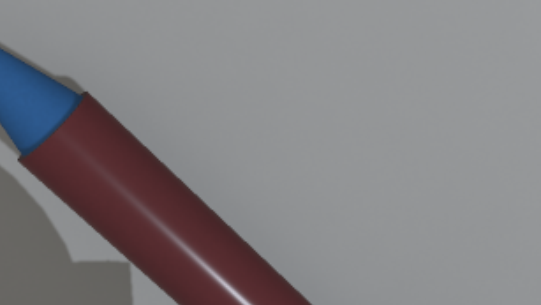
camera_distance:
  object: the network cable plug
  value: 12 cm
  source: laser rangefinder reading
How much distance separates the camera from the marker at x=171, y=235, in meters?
Roughly 0.148 m from the viewpoint.
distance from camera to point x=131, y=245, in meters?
Maybe 0.149 m.
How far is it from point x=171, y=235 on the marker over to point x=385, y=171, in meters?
I'd say 0.039 m.
